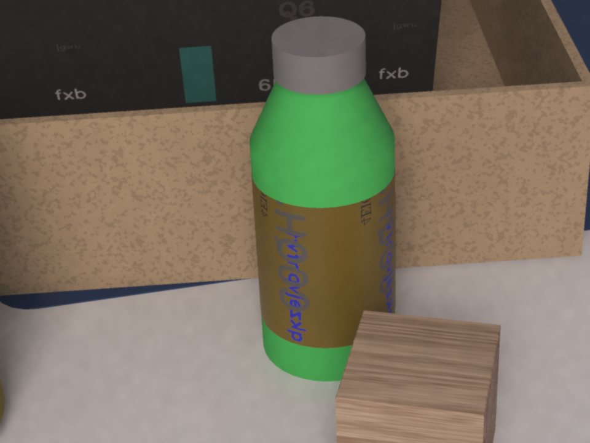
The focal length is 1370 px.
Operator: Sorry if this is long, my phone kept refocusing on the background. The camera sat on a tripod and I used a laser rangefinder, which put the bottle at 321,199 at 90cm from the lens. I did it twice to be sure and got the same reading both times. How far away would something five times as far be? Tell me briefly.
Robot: It works out to 450cm.
